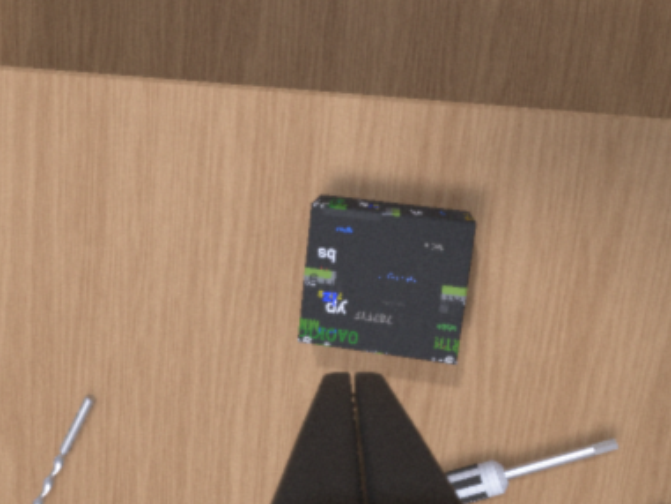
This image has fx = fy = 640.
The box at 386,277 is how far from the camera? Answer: 25.3 centimetres
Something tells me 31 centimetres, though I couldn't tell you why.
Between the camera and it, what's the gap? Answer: 25.3 centimetres
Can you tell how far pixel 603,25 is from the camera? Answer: 99.4 centimetres
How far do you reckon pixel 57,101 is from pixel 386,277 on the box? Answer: 16.9 centimetres
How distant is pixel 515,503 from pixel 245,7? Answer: 93 centimetres
